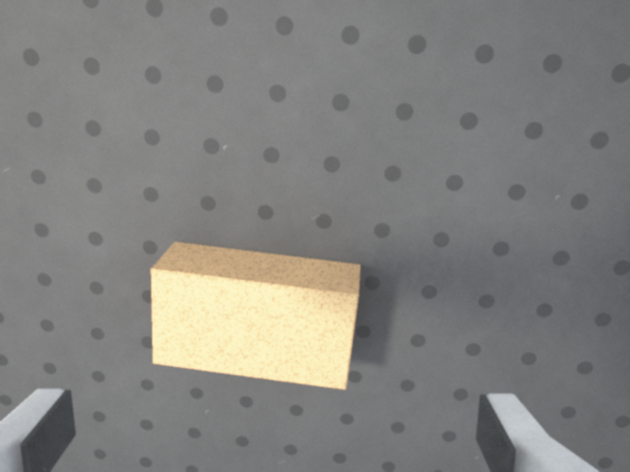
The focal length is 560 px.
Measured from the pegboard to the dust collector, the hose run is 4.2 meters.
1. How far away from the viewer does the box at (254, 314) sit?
0.254 meters
